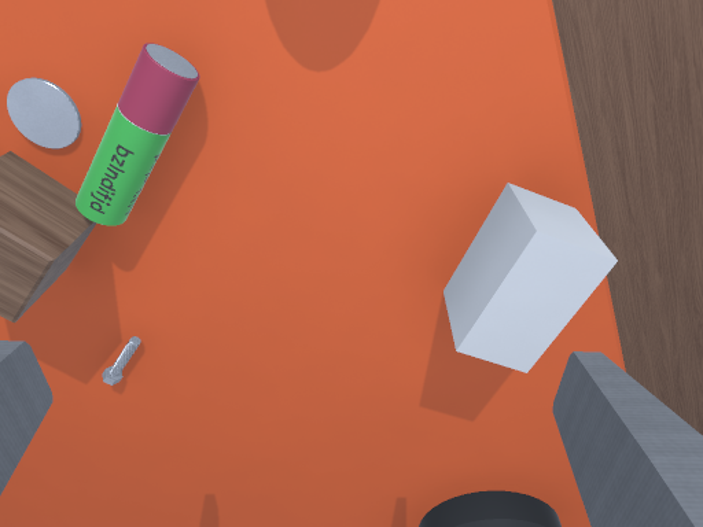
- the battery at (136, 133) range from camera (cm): 15.6
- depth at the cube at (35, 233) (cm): 16.3
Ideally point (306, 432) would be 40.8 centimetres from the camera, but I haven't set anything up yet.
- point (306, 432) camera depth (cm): 26.3
